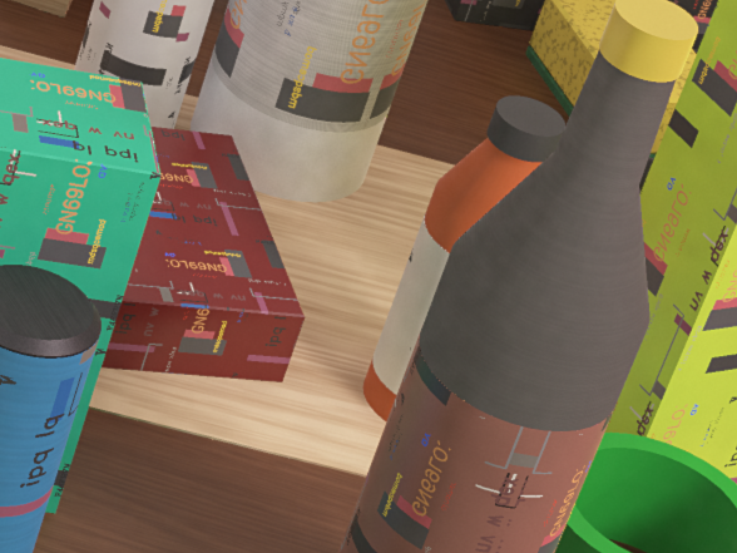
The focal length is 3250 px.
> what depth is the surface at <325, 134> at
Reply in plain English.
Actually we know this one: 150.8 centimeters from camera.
According to the information above, 150.8 centimeters.
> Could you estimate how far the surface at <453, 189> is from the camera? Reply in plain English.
The camera is 135 centimeters from the surface at <453, 189>.
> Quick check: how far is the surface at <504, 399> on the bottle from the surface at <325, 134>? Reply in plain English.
I get 38.2 centimeters.
